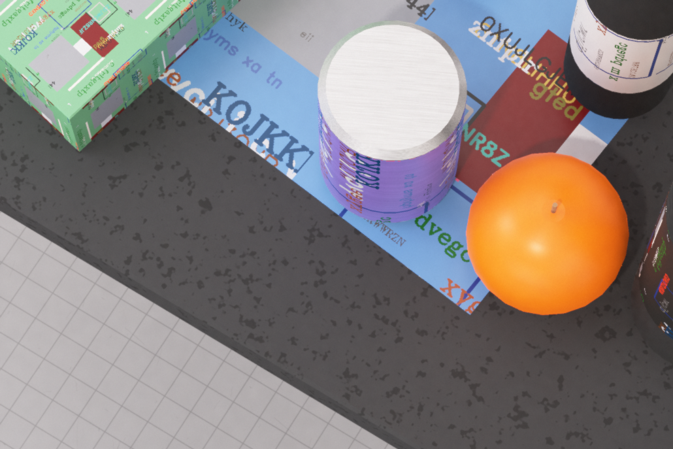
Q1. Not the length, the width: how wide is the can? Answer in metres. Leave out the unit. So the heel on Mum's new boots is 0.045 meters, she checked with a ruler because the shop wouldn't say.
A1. 0.07

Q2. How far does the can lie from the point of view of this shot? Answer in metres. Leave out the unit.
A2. 1.22

